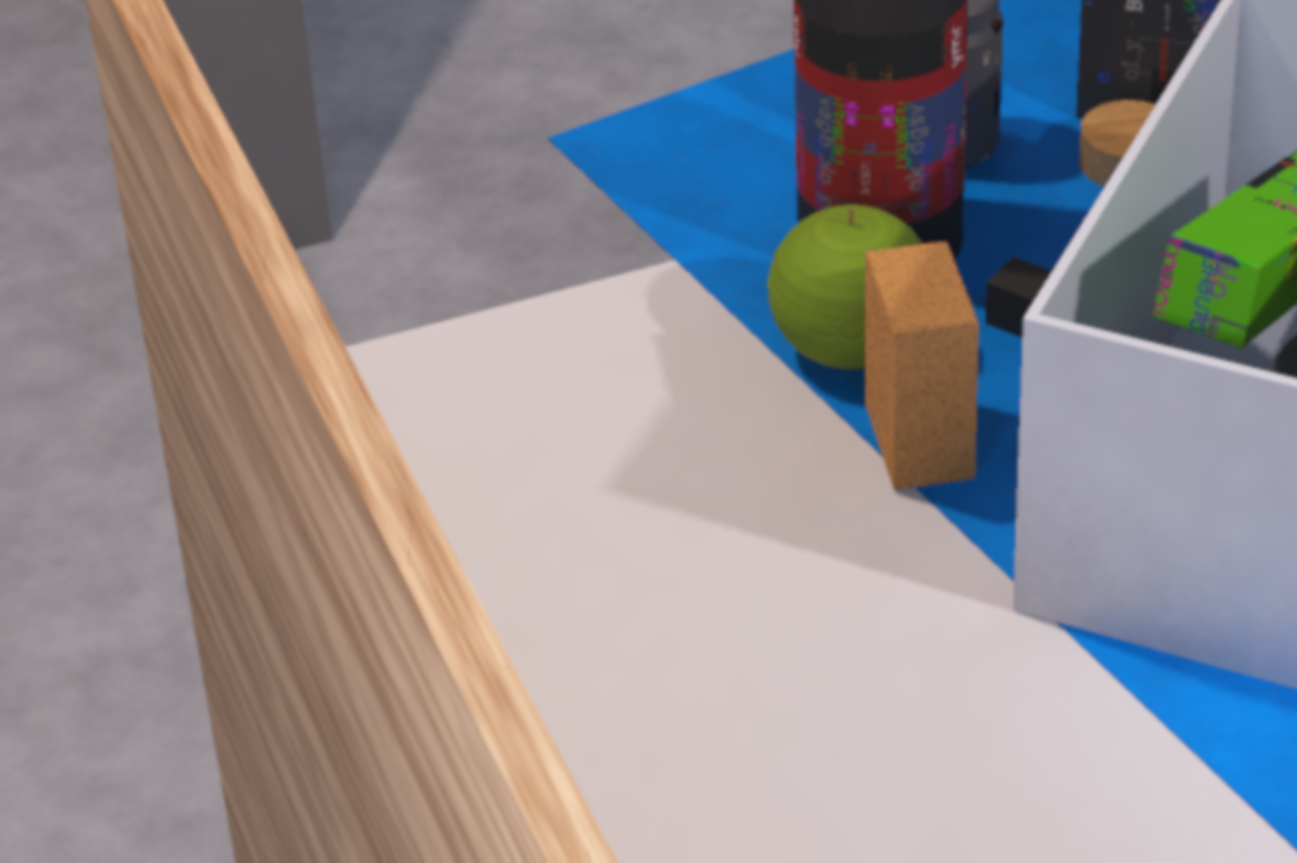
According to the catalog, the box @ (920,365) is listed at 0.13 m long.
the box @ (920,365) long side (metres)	0.13
